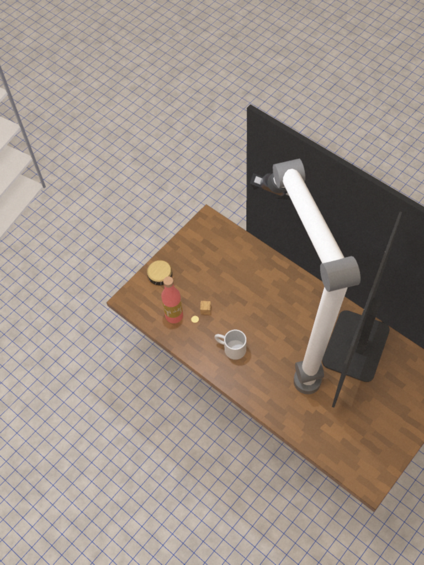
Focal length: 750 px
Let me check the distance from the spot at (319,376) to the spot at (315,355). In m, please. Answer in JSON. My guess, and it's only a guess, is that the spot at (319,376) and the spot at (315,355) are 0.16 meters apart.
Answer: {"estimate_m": 0.19}
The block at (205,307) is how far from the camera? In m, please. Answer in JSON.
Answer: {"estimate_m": 2.48}
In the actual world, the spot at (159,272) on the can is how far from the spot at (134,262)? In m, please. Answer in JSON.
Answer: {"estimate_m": 0.94}
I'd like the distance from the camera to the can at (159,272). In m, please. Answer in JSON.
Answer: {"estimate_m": 2.55}
